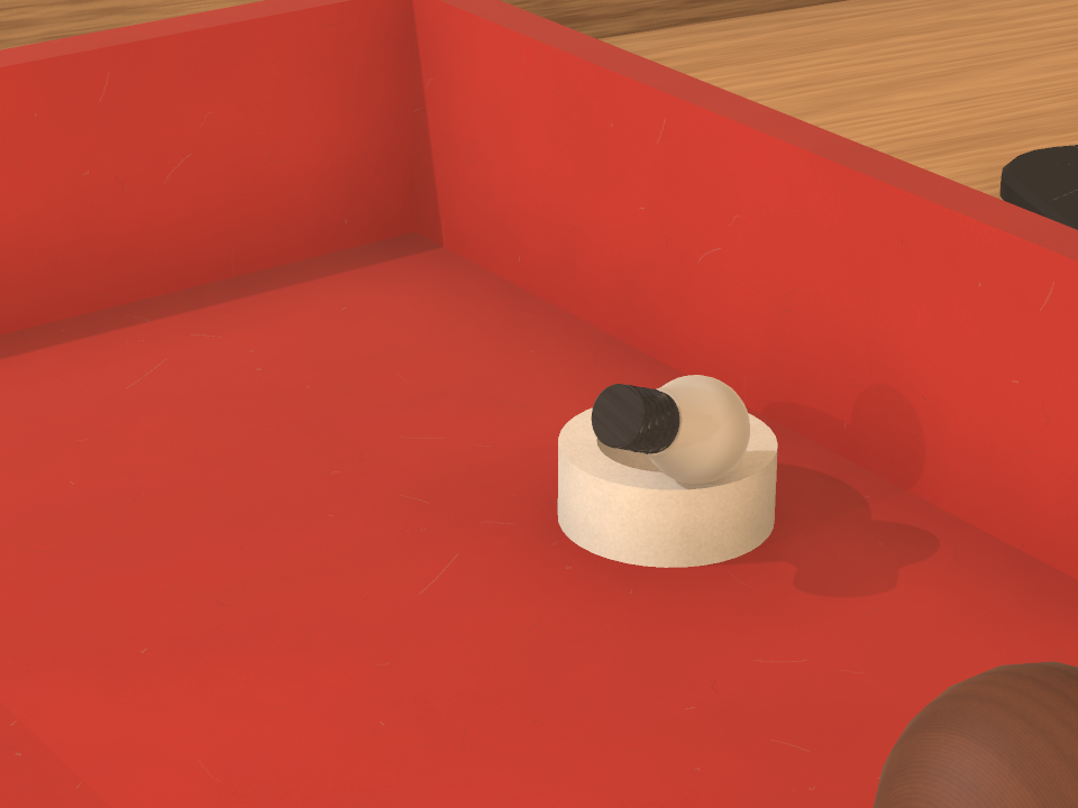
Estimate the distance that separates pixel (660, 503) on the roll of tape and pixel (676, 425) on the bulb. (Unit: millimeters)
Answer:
25 millimetres.
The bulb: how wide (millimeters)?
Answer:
22 millimetres.
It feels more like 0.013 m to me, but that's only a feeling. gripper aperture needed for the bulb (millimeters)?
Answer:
22 millimetres.
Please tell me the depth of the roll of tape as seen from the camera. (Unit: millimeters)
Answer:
597 millimetres.
